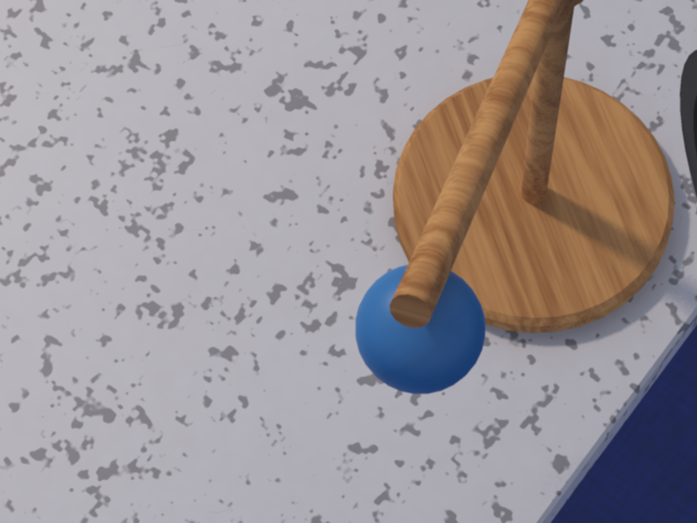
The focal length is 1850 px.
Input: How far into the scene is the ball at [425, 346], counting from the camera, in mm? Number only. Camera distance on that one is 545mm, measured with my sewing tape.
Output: 545
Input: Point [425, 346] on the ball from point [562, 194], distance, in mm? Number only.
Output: 330
